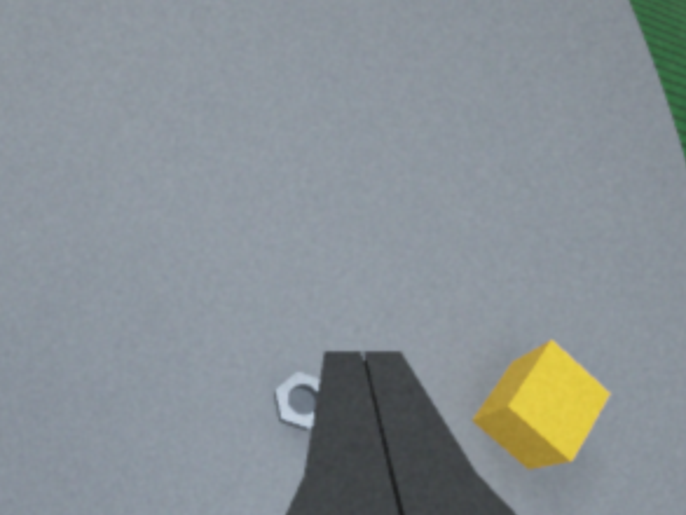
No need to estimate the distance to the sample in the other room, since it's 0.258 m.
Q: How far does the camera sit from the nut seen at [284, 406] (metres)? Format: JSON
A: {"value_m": 0.288}
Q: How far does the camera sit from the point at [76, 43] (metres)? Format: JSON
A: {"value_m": 0.371}
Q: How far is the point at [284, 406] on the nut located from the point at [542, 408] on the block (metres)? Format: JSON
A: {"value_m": 0.131}
